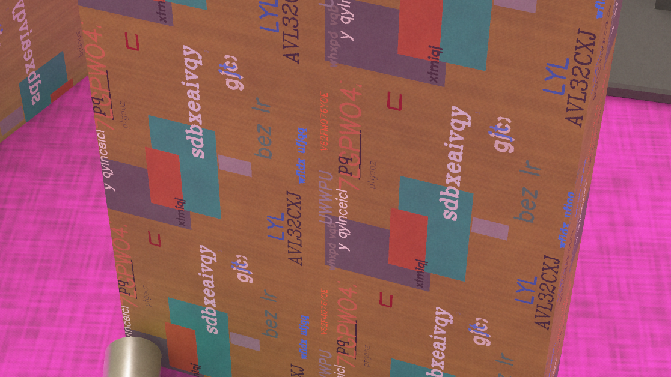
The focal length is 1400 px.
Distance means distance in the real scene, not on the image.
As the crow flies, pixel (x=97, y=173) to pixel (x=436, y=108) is 31.1 cm.
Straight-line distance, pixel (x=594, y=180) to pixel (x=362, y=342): 22 cm.
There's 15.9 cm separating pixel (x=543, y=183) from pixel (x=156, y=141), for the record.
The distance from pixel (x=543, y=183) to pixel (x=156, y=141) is 15.9 cm.
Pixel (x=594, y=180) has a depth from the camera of 76.4 cm.
